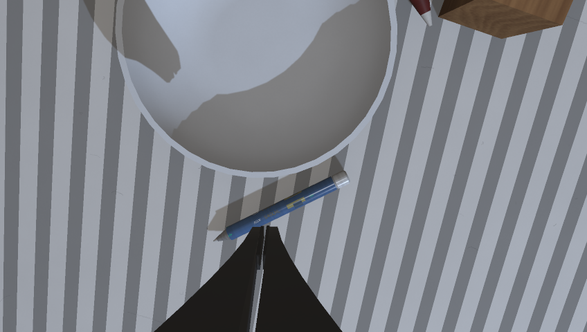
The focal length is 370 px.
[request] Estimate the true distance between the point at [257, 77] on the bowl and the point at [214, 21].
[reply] Roughly 1.4in.
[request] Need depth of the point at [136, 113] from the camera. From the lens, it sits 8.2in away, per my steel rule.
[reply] 8.2in from the camera.
